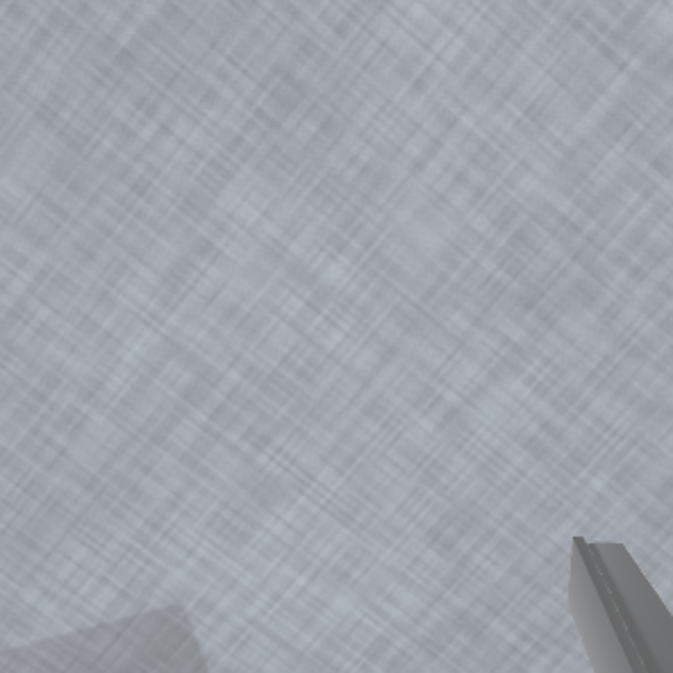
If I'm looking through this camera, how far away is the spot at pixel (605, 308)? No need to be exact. Approx. 8 inches
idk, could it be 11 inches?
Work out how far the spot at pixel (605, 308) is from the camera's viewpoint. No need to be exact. Approx. 8 inches
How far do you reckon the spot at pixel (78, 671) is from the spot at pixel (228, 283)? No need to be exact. Approx. 4 inches
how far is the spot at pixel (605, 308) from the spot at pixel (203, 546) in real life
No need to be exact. Approx. 4 inches
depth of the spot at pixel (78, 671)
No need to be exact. Approx. 9 inches
